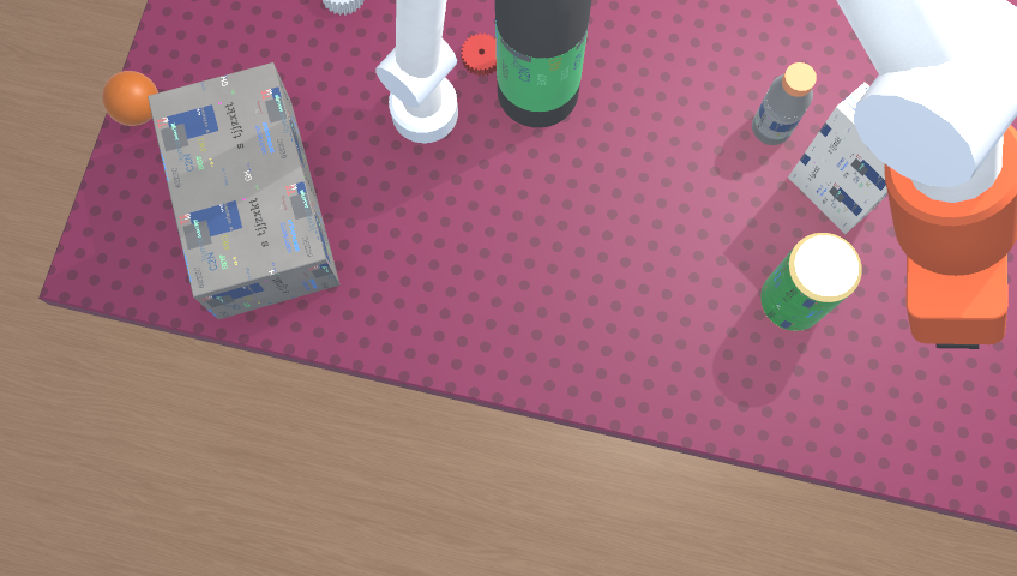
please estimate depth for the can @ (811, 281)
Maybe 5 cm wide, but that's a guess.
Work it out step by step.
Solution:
Actual size ~ 6.1 cm
Endpoints: (786, 258), (834, 306)
Apparent size = sqrt((834 - 786)**2 + (306 - 258)**2) = 68 px
Focal length ~ 1060 px
Distance from the camera = focal length * actual size / apparent size = 1060 * 6.1 / 68 = 95.1 cm
